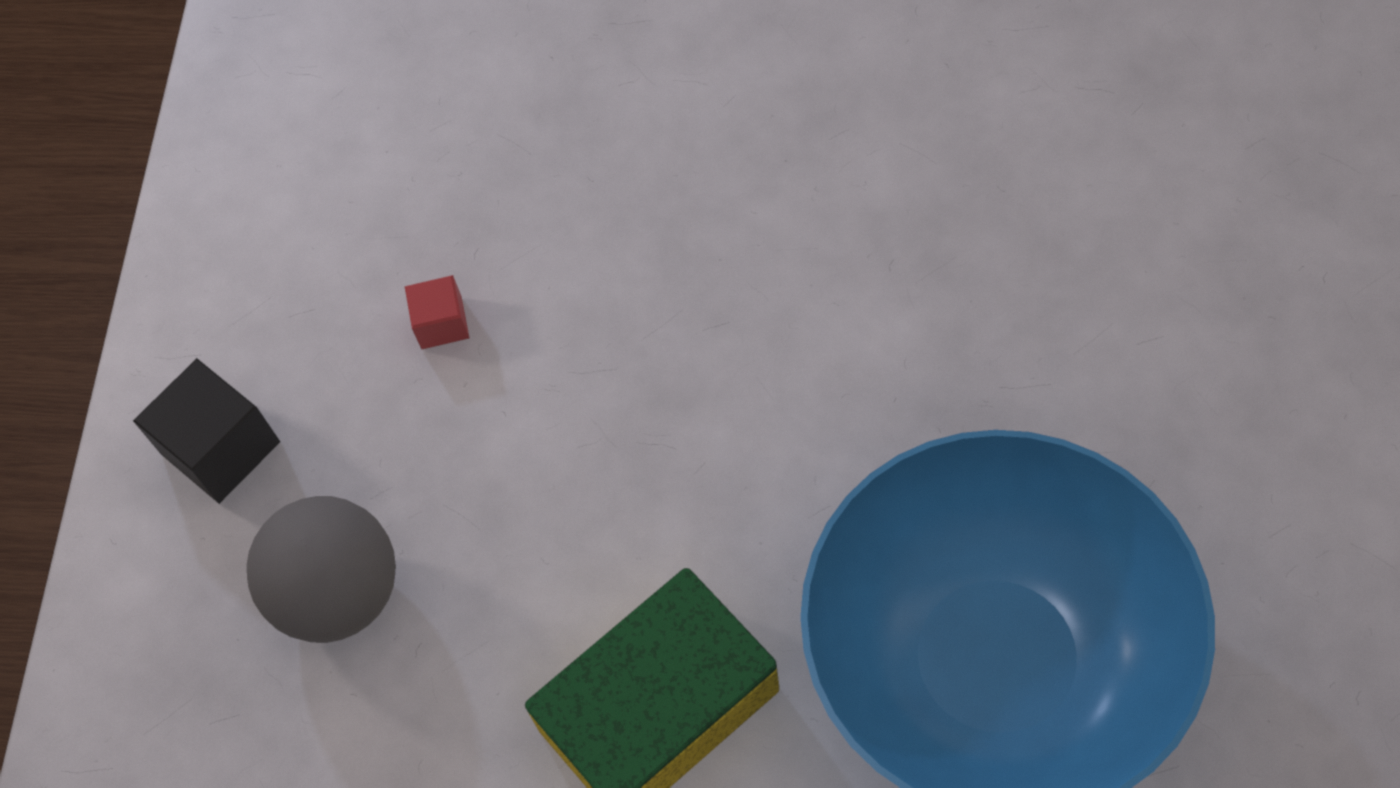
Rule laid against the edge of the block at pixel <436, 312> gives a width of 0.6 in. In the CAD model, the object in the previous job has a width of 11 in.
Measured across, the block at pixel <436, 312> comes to 0.6 in.
